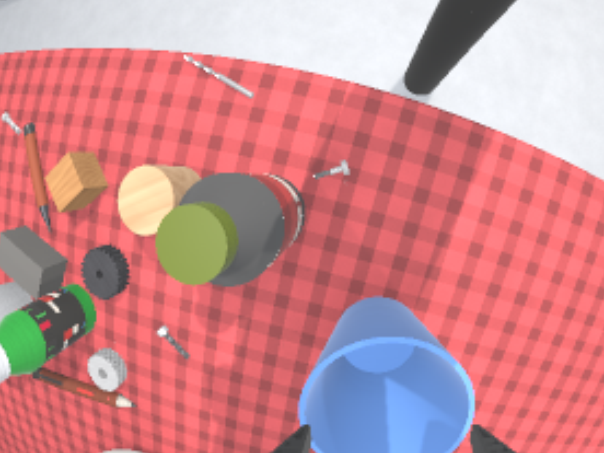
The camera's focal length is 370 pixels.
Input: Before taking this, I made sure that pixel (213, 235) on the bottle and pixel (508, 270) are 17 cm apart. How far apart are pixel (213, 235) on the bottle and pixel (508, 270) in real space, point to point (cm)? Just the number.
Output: 17
